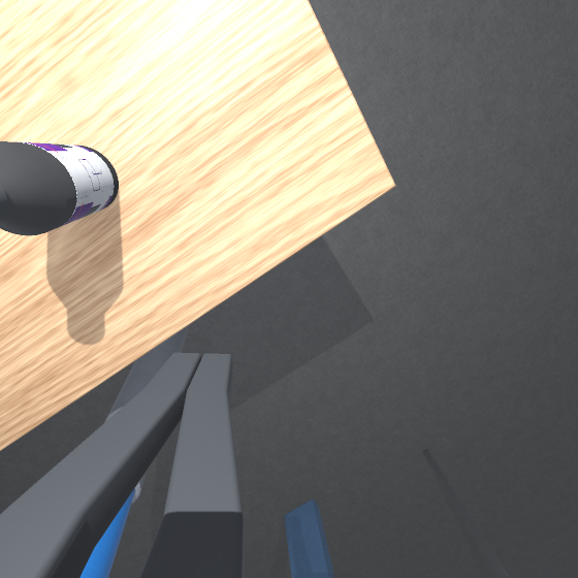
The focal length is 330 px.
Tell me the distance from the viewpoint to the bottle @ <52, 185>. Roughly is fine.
roughly 23 centimeters
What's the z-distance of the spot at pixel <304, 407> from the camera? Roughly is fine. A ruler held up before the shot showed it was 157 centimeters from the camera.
157 centimeters
